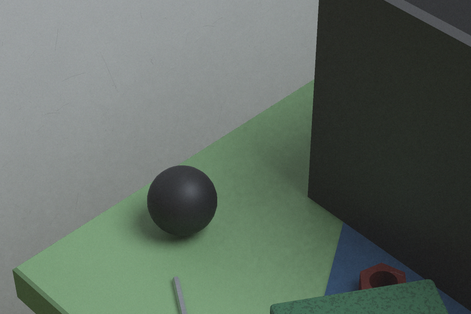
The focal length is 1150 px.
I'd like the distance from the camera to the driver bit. Somewhere near 0.66 metres.
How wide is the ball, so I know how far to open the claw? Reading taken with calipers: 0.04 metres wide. 0.04 metres wide.
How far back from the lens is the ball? The camera is 0.64 metres from the ball.
